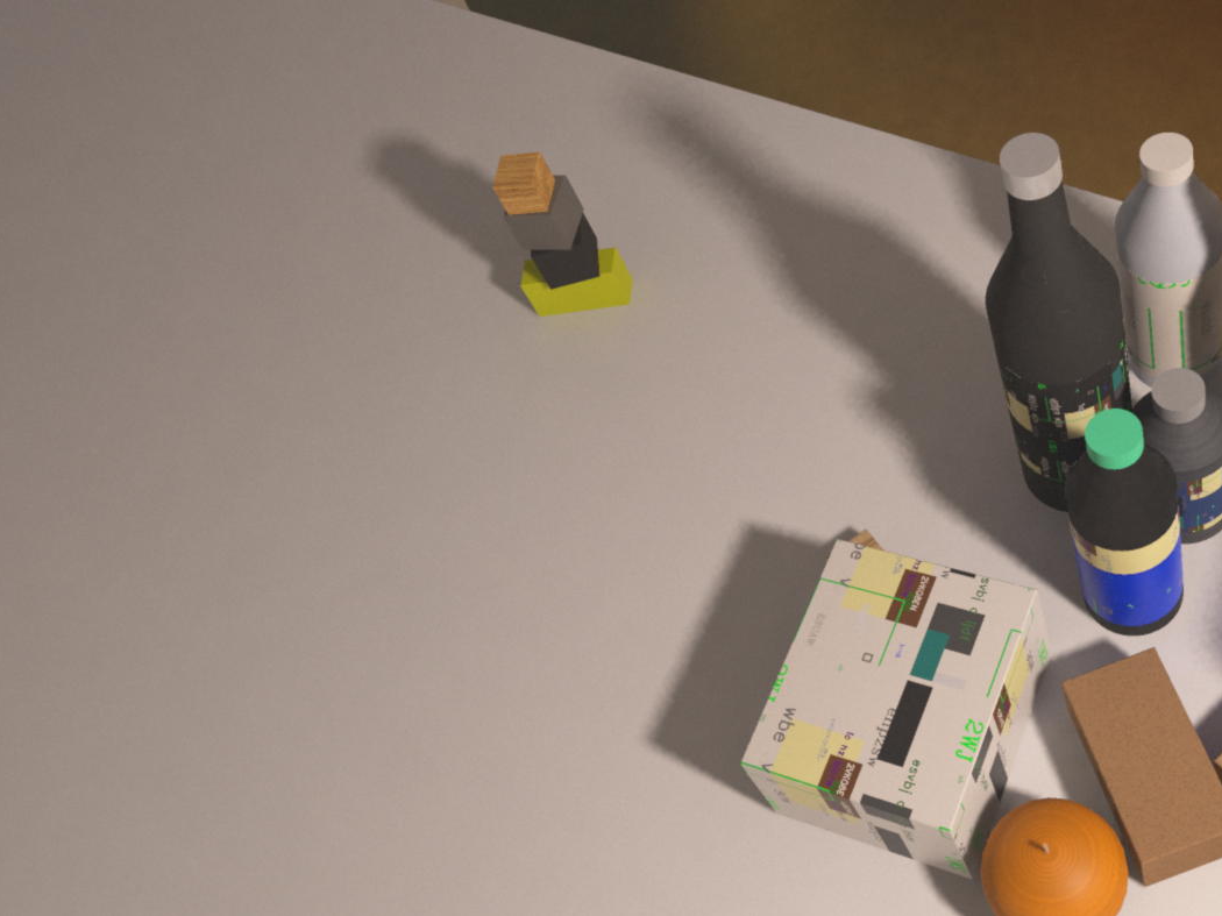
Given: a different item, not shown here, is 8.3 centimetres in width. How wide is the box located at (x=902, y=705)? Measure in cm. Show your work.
Distance from the camera ~ 89.1 cm
Opposite edges: (785, 659), (1020, 741)
Size in pixels = sqrt((1020 - 785)**2 + (741 - 659)**2) = 249 px
Focal length ~ 1520 px
Actual size = distance from the camera * size in pixels / focal length = 89.1 * 249 / 1520 = 14.6 cm
